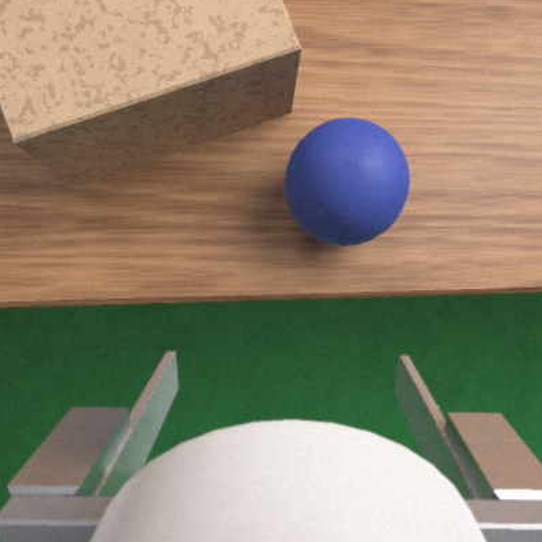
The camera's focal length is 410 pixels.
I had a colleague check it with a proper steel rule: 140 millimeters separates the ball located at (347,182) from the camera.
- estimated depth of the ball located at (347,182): 140 millimeters.
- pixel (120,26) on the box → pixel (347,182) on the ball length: 91 millimeters.
